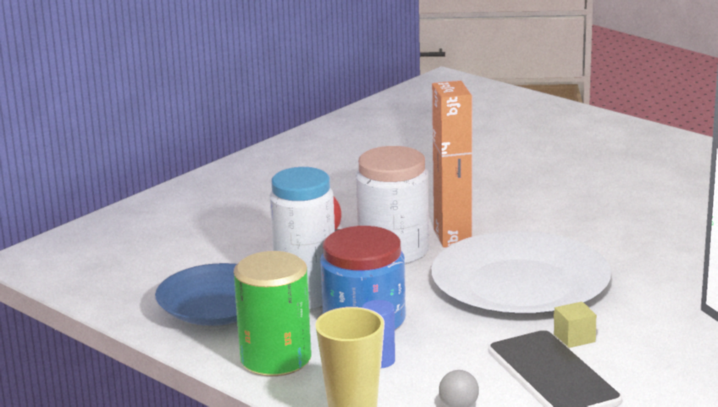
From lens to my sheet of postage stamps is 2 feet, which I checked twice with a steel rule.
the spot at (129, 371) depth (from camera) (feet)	7
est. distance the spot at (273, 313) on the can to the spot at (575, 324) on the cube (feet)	1
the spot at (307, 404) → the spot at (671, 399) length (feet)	1
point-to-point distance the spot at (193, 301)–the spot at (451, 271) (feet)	1
